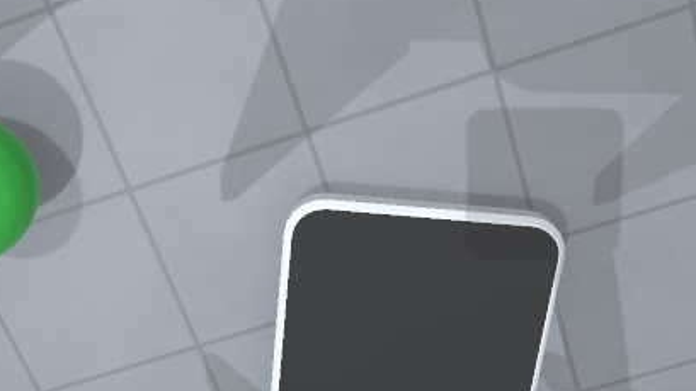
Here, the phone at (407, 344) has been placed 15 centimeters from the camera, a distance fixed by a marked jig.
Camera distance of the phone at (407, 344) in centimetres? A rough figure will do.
15 centimeters
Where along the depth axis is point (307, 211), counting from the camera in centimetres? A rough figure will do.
about 14 centimeters
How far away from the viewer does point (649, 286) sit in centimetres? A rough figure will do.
about 15 centimeters
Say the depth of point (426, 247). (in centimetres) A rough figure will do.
about 14 centimeters
